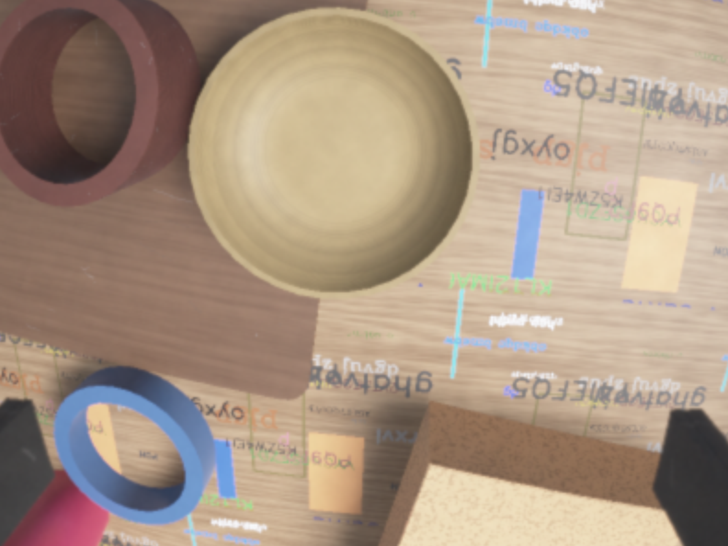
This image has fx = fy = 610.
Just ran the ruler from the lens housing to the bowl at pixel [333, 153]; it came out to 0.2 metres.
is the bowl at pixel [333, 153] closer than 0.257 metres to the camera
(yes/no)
yes

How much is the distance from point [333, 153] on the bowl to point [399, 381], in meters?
around 0.09 metres

